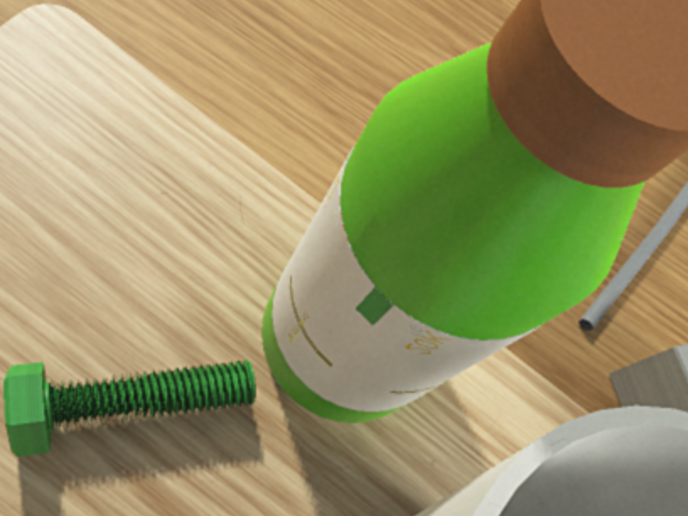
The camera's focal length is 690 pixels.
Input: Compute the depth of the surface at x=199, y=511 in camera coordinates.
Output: 16.2 cm
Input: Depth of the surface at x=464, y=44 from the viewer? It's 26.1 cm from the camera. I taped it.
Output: 26.1 cm
